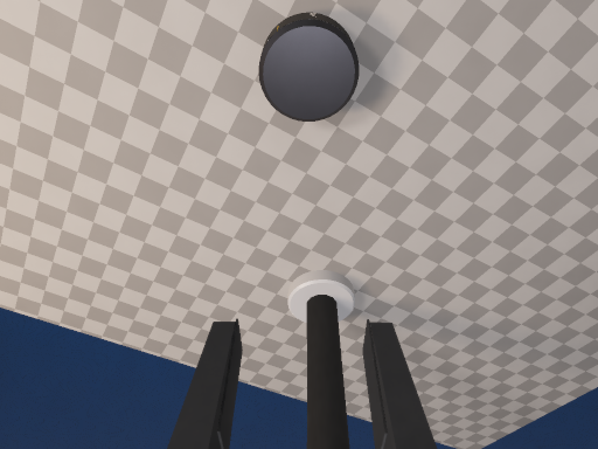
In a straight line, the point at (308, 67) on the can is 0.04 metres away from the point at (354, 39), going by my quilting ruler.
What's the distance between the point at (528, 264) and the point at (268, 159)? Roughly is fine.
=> 0.26 metres
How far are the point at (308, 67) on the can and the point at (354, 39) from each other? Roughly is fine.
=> 0.04 metres
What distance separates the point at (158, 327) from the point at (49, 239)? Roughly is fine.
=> 0.14 metres
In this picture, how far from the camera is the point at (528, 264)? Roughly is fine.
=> 0.38 metres
